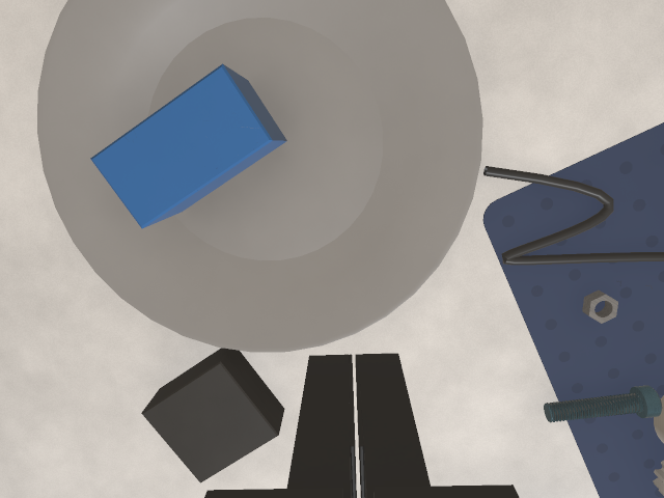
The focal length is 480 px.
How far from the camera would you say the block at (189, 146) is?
approx. 21.3 centimeters
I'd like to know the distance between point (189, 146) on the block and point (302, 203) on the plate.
approx. 8.2 centimeters
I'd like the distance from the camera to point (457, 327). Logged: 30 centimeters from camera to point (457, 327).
30 centimeters
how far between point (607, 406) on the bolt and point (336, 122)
approx. 23.8 centimeters
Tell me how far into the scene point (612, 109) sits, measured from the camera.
approx. 26.9 centimeters
